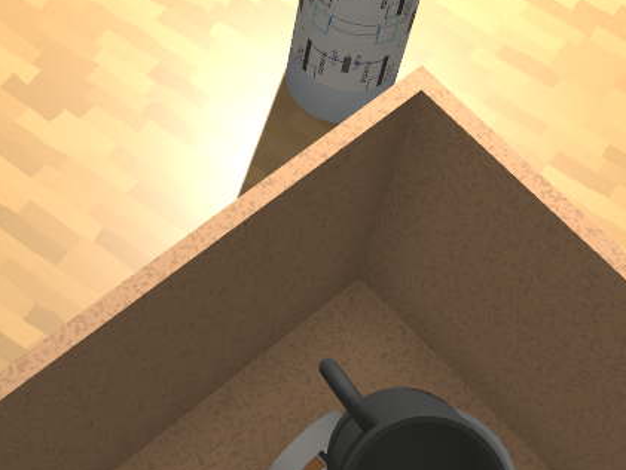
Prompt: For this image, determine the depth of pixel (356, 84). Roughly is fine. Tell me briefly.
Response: Somewhere near 102 cm.

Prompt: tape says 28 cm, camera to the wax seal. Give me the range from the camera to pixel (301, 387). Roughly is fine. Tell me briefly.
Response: Somewhere near 96 cm.

